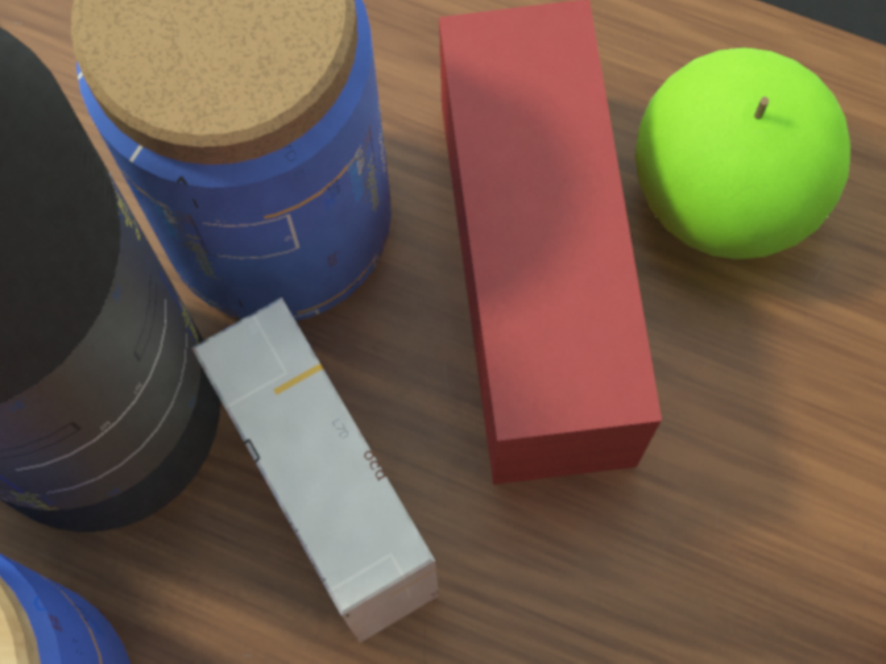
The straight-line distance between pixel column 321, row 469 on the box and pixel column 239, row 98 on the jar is 3.8 inches.
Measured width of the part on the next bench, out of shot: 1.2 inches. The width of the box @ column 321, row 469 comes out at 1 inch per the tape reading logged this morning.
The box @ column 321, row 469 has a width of 1 inch.
